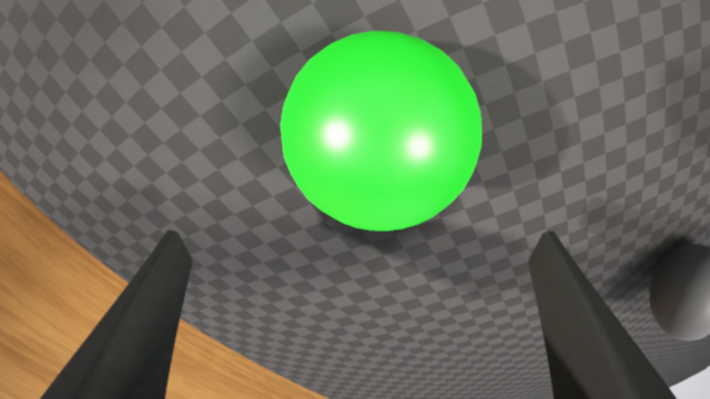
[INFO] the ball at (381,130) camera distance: 62 millimeters
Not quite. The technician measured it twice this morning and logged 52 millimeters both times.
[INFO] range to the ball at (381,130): 52 millimeters
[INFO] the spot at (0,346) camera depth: 219 millimeters
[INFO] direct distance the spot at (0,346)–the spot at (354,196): 425 millimeters
